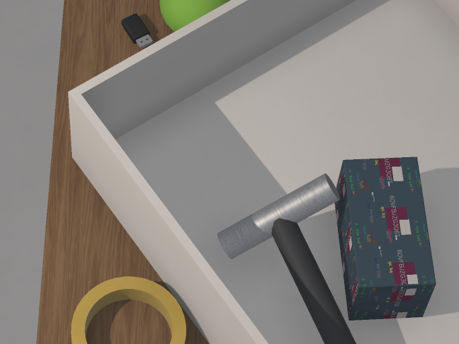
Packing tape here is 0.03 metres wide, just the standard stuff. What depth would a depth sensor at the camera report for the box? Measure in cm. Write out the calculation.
Physical size ≈ 14.1 cm
Opposite edges: (375, 159), (394, 317)
Size in pixels = √((394 − 375)² + (317 − 159)²) = 159 px
Focal length ≈ 1640 px
Depth = focal length × physical size ÷ size in pixels = 1640 × 14.1 ÷ 159 = 145.4 cm
